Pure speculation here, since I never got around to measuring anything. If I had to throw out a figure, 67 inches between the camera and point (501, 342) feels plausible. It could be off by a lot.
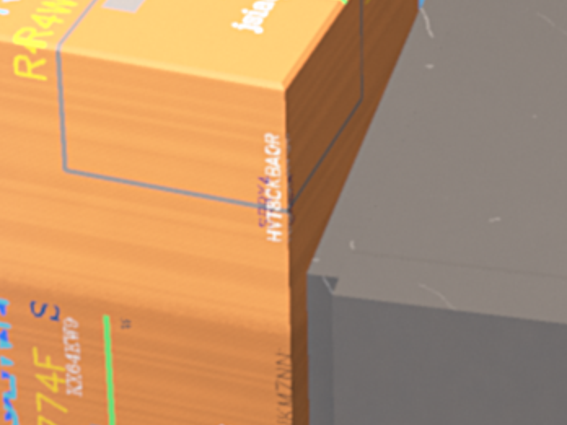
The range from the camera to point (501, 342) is 14.8 inches.
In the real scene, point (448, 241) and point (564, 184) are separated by 0.6 inches, point to point.
